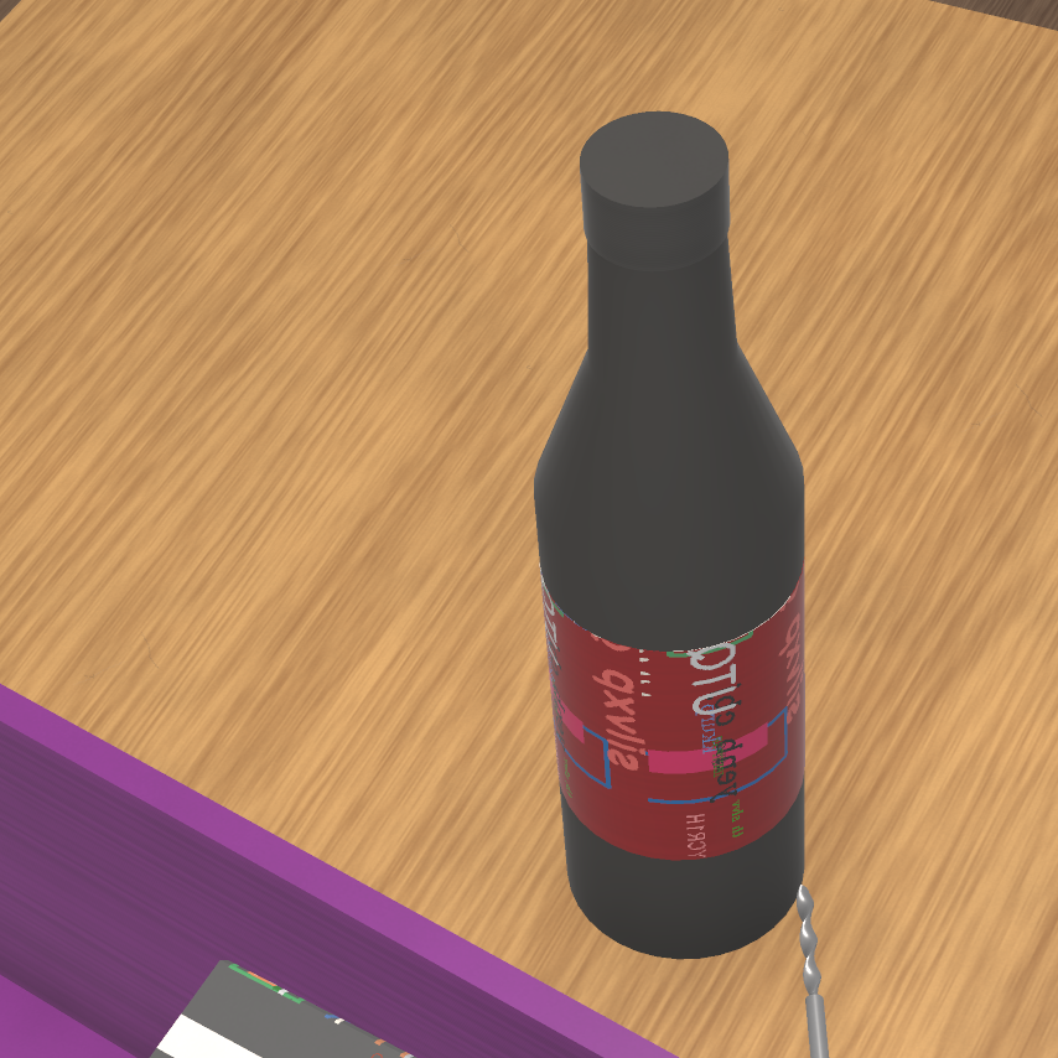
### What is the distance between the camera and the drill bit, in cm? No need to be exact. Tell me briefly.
The distance between the lens and the drill bit is 78 cm.

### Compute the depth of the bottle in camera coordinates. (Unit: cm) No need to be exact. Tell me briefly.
The distance between the lens and the bottle is 69 cm.

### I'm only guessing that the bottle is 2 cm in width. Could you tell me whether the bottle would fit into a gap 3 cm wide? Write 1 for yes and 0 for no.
0

